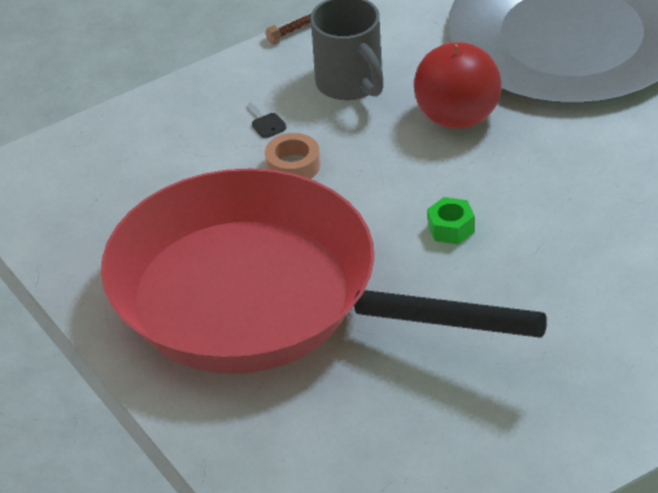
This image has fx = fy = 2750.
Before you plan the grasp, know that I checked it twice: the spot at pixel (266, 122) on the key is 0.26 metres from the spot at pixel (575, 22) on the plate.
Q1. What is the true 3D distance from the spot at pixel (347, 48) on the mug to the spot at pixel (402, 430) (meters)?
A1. I get 0.35 metres.

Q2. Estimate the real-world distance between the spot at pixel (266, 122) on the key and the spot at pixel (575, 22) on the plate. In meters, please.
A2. 0.26 metres

